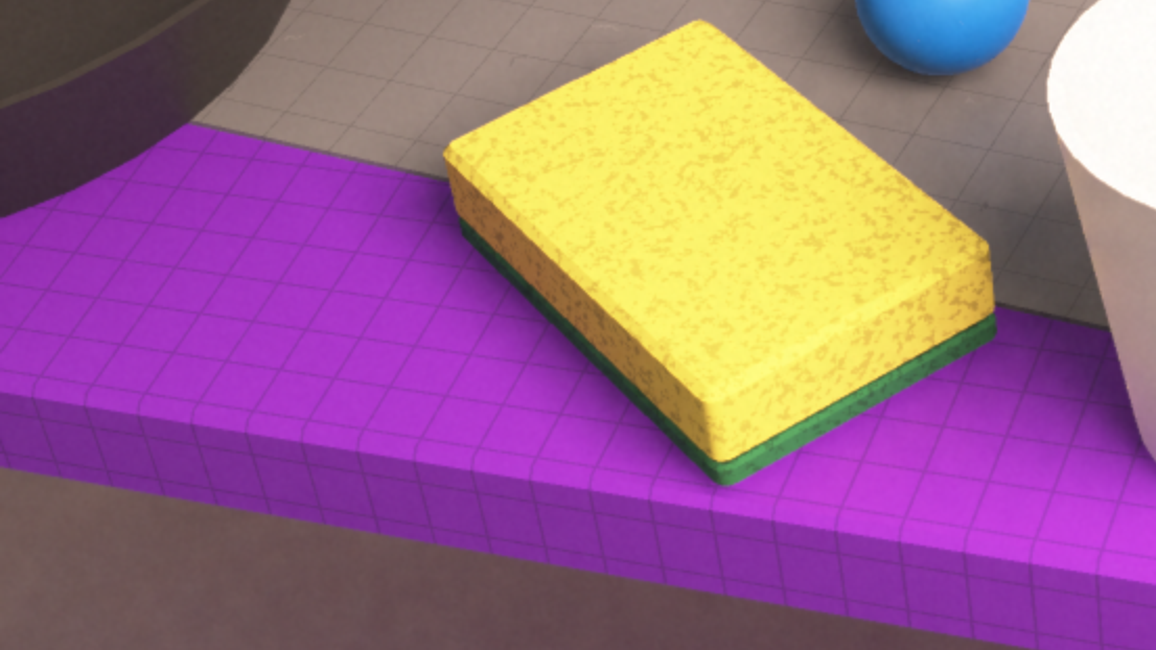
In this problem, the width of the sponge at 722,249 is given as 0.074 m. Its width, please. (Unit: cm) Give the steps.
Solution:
Actual size = 7.4 cm (given)
There's nothing to calculate: the width is 7.4 cm.
